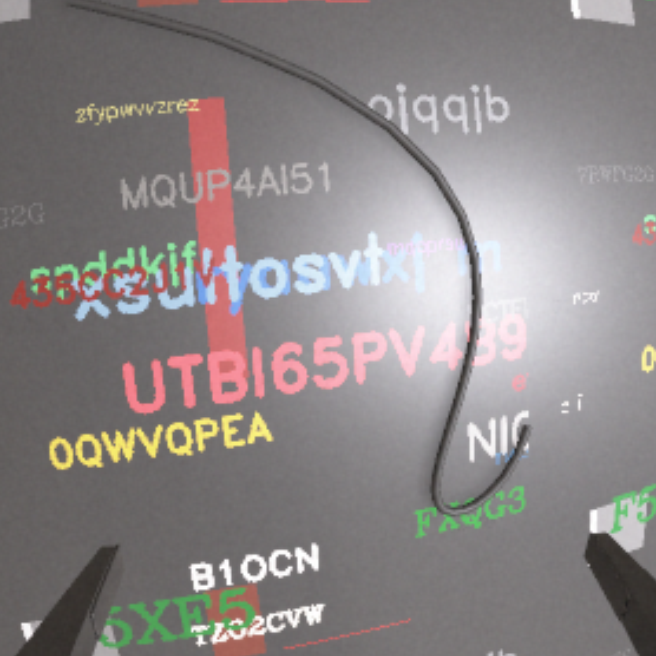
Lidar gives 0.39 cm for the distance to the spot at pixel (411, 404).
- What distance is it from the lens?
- It looks closer to 0.388 m, so I'd double-check that 0.39 cm.
